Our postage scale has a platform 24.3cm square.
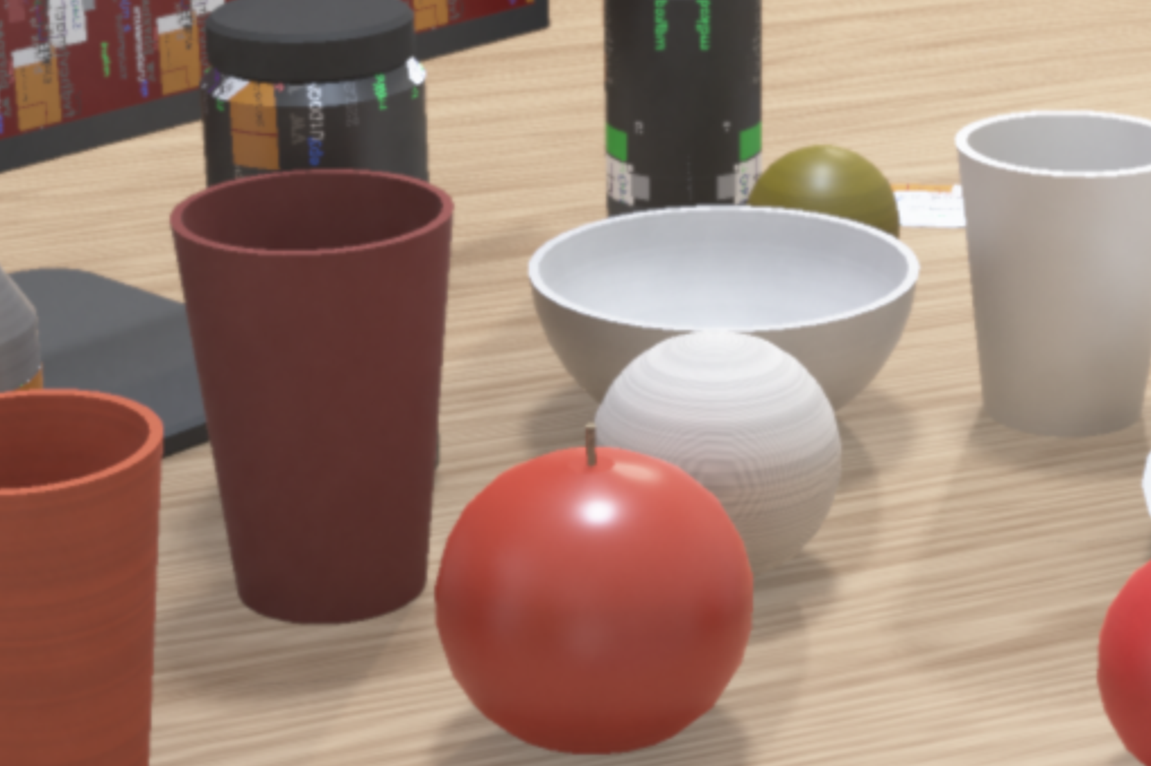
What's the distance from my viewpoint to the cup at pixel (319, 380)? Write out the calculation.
Real span: about 12.8 cm
Edge pixels: (312, 170), (312, 624)
Span in the image = 624 - 170 = 454 px
Focal length: about 2780 px
Depth = focal length * real span / span in the image = 2780 * 12.8 / 454 = 78.4 cm
